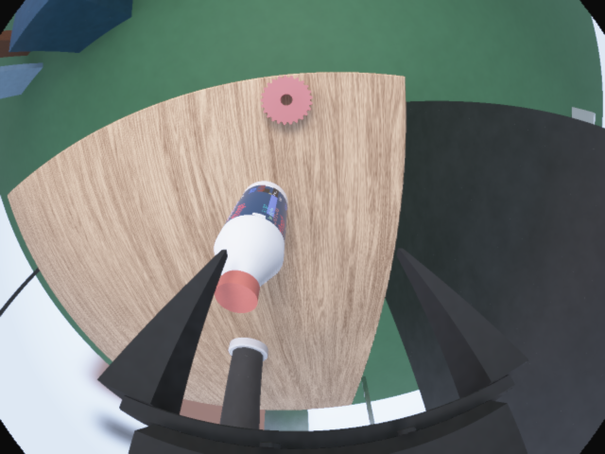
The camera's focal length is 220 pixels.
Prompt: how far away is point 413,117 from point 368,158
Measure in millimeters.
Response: 682 millimeters

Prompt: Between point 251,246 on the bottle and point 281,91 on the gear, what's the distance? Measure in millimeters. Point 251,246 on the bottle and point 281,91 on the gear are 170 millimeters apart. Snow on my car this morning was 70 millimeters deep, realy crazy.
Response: 170 millimeters

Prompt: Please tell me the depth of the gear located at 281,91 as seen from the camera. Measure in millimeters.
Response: 211 millimeters

